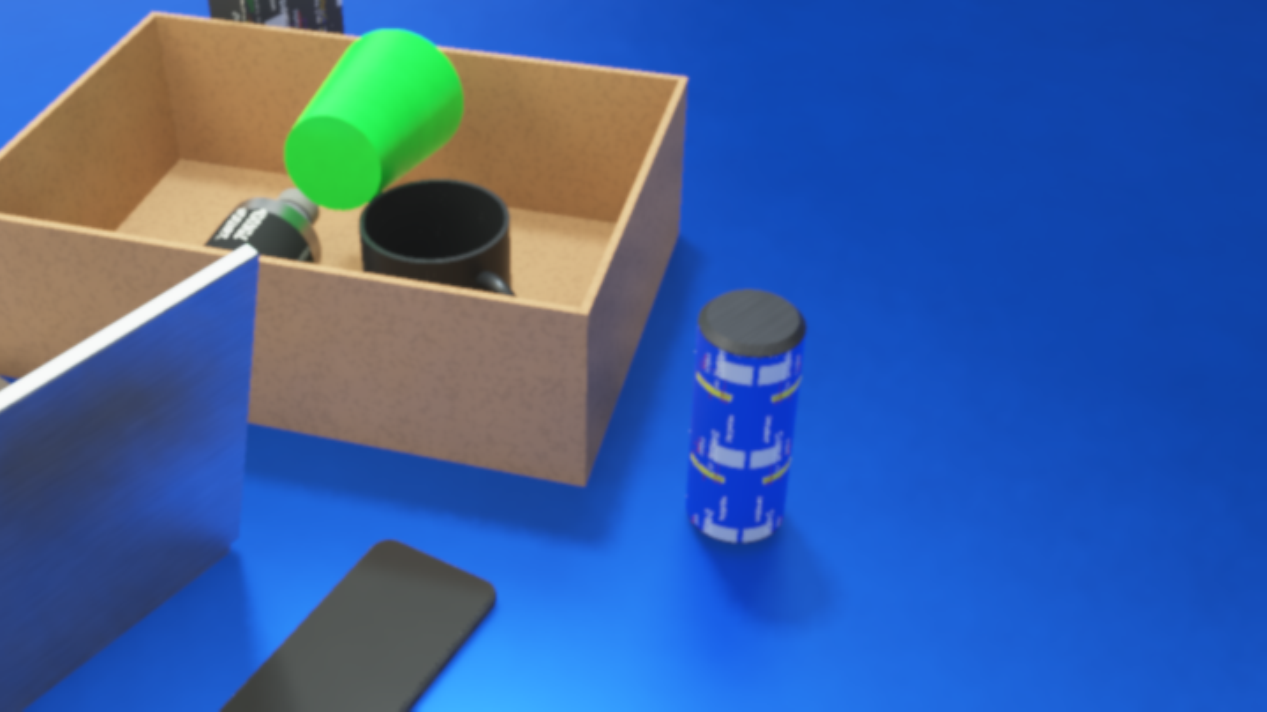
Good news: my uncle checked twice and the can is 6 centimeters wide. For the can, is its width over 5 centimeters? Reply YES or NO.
YES
